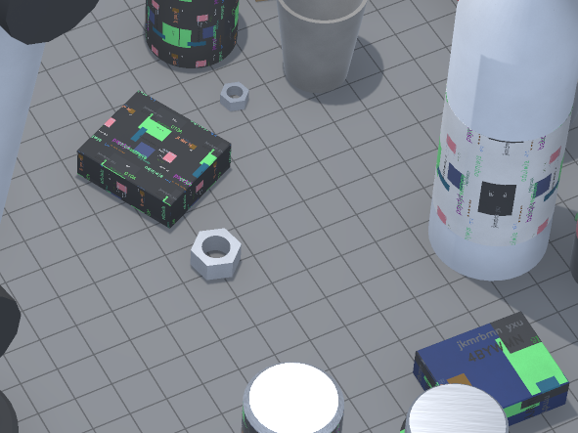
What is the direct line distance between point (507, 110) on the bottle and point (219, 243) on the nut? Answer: approximately 0.26 metres
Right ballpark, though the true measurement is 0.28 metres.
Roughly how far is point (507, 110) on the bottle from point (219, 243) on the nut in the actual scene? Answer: 0.28 metres
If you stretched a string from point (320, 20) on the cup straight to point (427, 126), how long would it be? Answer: approximately 0.13 metres
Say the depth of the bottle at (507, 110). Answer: approximately 2.2 metres
